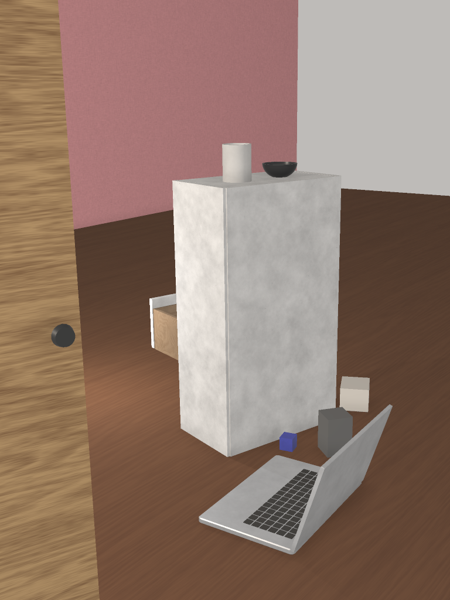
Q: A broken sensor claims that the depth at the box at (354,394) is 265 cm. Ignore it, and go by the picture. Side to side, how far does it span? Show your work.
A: Distance ≈ 206.5 cm
Edge pixels: (339, 393), (369, 395)
Size in pixels = √((369 − 339)² + (395 − 393)²) = 30 px
Focal length ≈ 760 px
True size = distance × size in pixels ÷ focal length = 206.5 × 30 ÷ 760 = 8.2 cm
